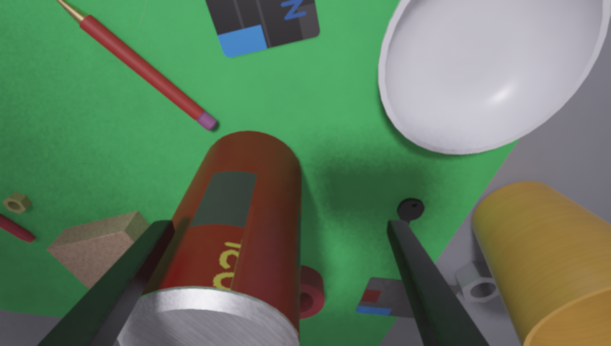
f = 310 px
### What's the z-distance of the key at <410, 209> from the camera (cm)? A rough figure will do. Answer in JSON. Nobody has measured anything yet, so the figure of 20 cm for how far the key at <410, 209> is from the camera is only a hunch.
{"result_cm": 23}

